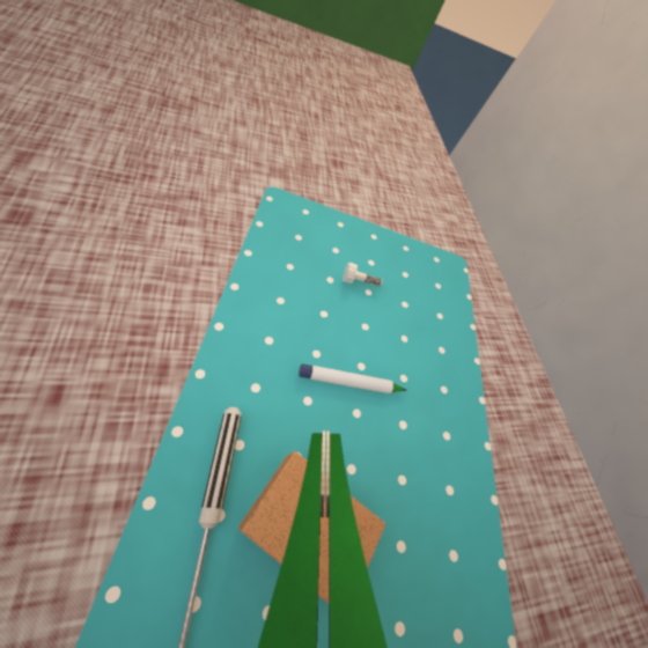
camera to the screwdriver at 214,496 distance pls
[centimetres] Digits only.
18.2
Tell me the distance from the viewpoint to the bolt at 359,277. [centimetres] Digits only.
30.1
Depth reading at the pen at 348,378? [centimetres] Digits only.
24.6
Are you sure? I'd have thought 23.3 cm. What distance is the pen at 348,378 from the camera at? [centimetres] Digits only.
24.6
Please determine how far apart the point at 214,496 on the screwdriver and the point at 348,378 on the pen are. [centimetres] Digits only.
12.1
